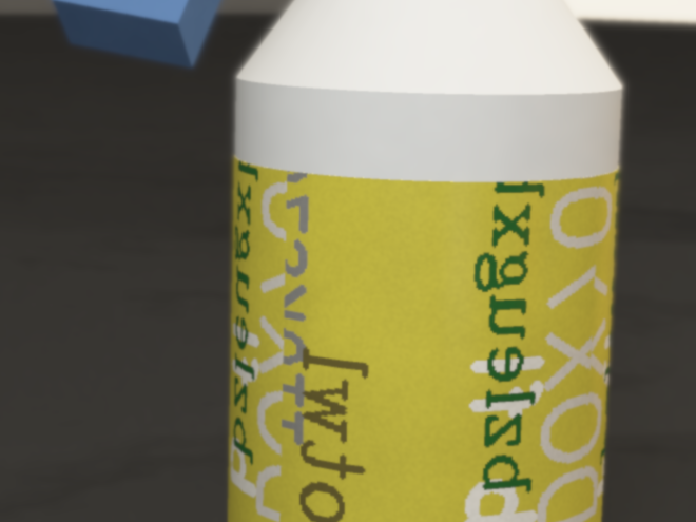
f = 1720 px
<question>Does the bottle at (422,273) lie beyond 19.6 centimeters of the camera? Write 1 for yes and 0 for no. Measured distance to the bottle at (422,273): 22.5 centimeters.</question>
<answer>1</answer>
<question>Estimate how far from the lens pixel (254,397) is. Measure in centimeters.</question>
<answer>24.1 centimeters</answer>
